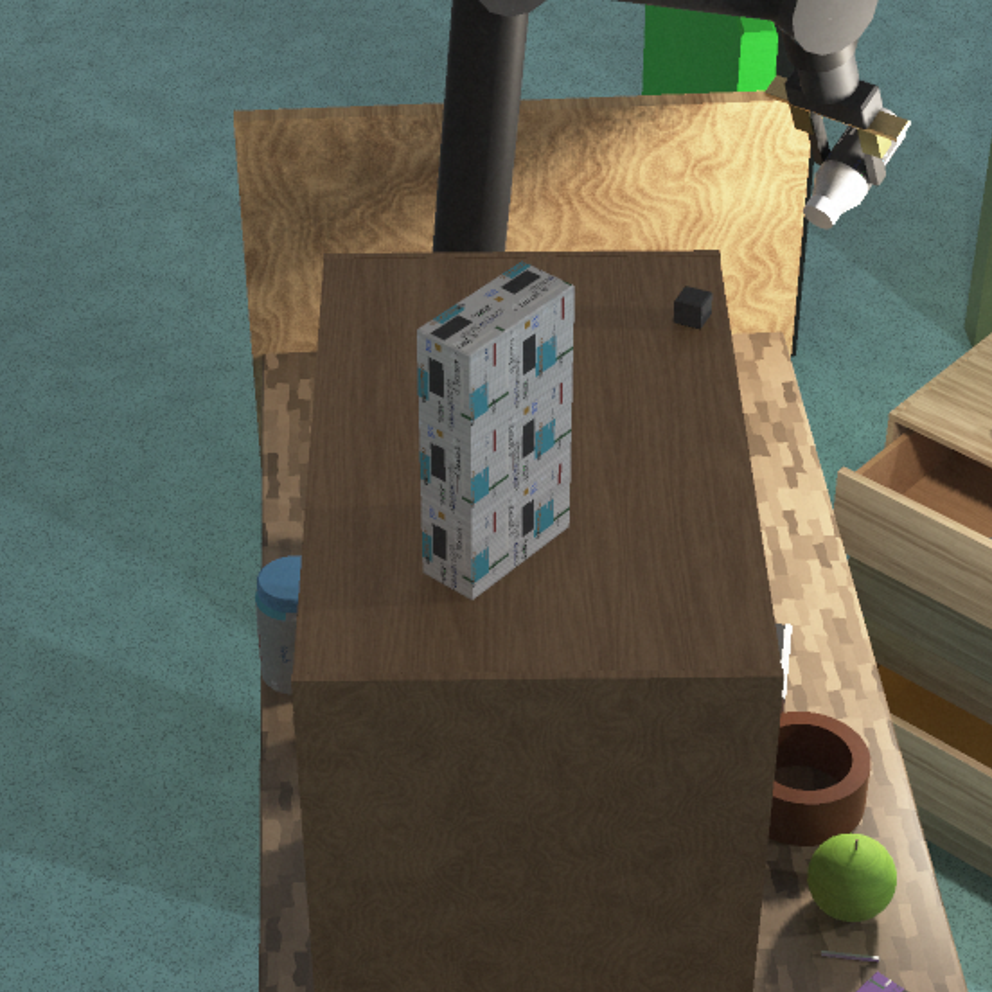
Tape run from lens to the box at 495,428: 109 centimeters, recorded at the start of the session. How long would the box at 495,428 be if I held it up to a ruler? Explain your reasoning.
Depth ~ 109.0 cm (as stated)
Endpoints: (489, 587), (496, 278)
Apparent size = sqrt((496 - 489)**2 + (587 - 278)**2) = 309 px
Focal length ~ 2460 px
Physical size = depth * apparent size / focal length = 109.0 * 309 / 2460 = 13.7 cm
